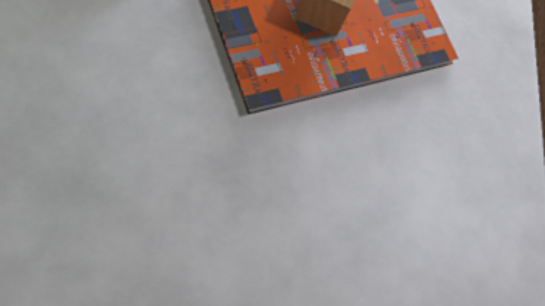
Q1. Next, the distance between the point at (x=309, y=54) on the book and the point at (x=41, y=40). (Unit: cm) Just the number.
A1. 23.3

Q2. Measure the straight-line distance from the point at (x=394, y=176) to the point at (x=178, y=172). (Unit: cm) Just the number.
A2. 19

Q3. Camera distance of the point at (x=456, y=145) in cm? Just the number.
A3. 49.5

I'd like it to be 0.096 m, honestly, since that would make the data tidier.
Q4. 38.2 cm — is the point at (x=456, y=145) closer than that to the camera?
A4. No.

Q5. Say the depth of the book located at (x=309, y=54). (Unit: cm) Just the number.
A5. 48.8

